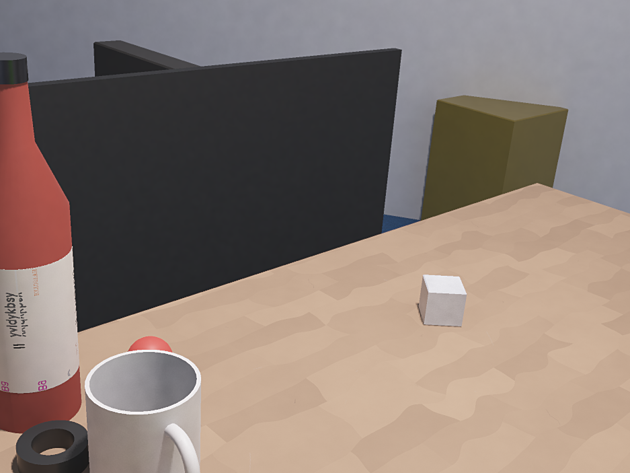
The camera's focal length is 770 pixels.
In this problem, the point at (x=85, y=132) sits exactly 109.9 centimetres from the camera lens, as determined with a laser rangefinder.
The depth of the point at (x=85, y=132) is 109.9 centimetres.
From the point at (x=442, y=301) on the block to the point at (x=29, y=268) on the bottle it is 43.8 centimetres.
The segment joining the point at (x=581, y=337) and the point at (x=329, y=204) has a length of 73.9 centimetres.
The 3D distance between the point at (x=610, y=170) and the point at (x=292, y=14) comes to 155.9 centimetres.
